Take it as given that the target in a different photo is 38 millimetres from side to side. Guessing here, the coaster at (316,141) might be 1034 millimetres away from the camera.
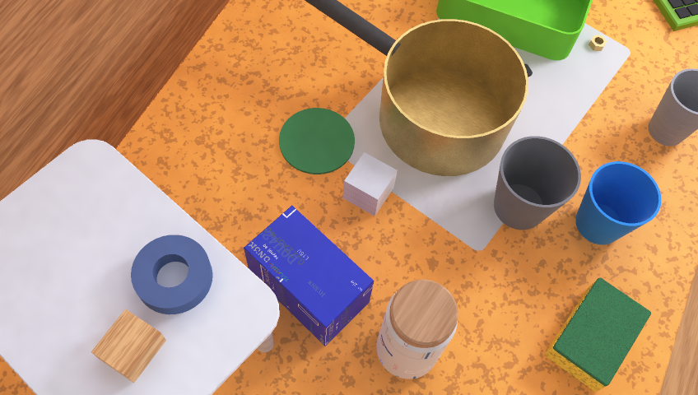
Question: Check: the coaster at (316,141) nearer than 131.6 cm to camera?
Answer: Yes

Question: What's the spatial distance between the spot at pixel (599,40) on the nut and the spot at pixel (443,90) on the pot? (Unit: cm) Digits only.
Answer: 24

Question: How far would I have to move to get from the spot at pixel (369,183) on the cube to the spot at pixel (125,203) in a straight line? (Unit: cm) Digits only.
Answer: 27.3

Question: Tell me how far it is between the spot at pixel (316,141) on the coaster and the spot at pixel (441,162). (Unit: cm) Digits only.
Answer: 15.9

